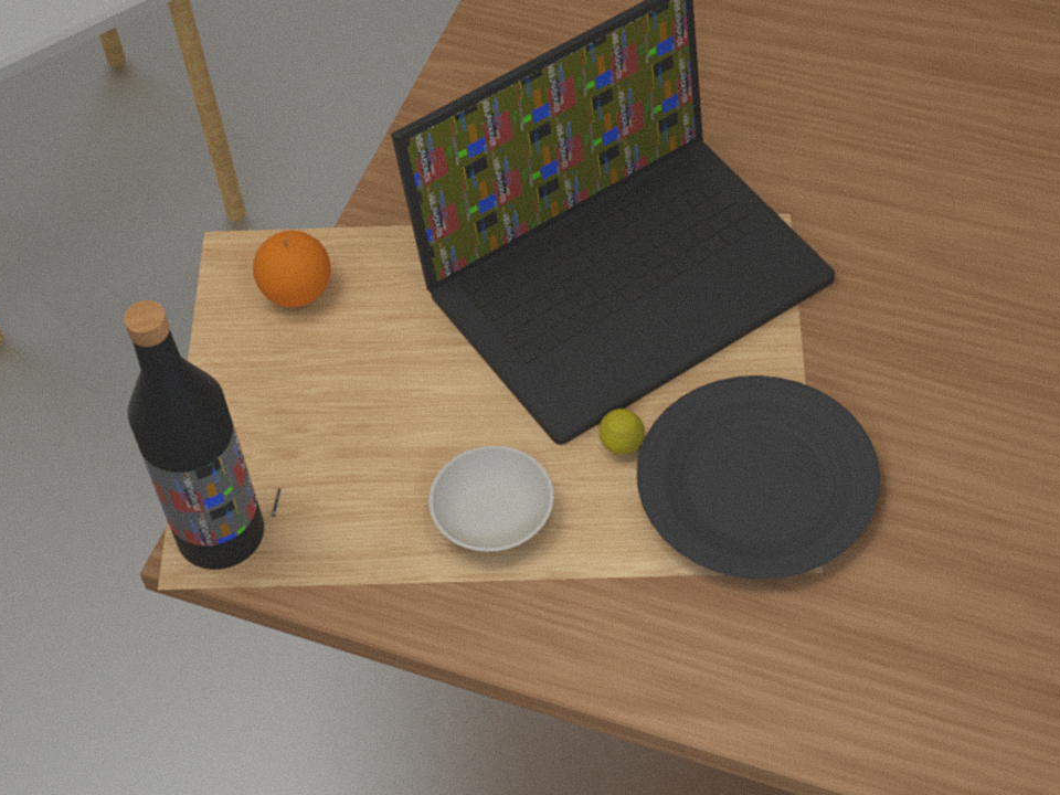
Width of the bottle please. Approximately 7 centimetres.
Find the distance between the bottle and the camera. Approximately 154 centimetres.
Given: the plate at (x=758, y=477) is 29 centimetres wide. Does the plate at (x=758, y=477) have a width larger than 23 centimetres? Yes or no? Yes.
